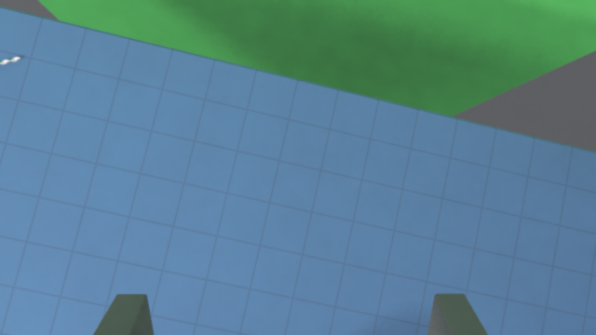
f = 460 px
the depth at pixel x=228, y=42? 1.013 m
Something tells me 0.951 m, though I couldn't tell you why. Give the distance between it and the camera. 1.013 m
